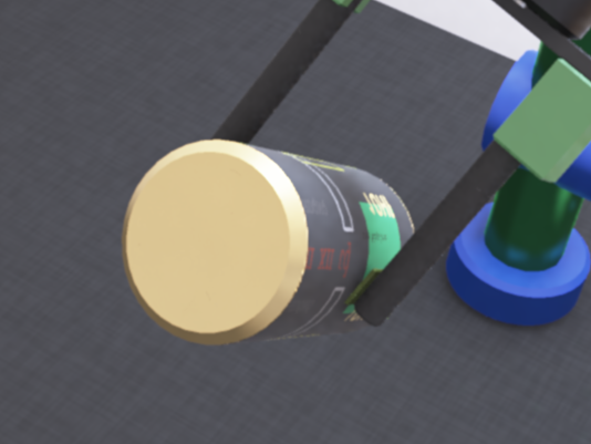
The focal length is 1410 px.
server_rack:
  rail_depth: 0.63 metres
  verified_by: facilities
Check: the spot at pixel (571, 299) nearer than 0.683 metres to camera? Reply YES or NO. NO
